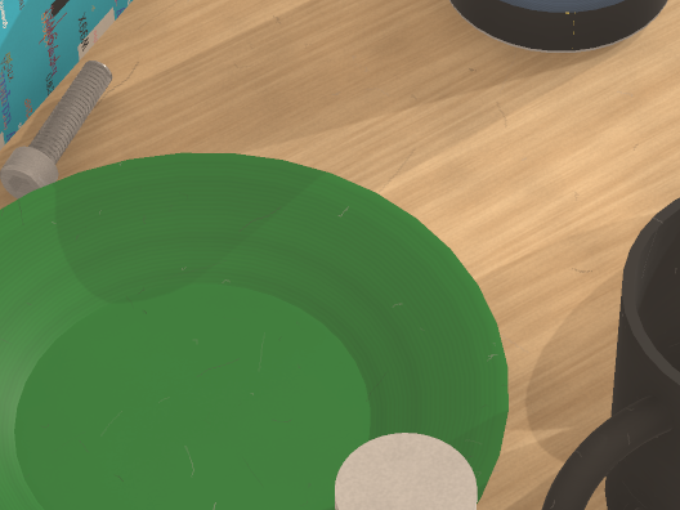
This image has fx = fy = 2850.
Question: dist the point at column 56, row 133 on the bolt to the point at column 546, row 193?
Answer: 14.8cm

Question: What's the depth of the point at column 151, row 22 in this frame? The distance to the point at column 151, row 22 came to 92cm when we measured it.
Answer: 92cm

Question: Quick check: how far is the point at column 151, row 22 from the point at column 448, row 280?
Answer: 15.8cm

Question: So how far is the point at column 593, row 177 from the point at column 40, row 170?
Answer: 16.8cm

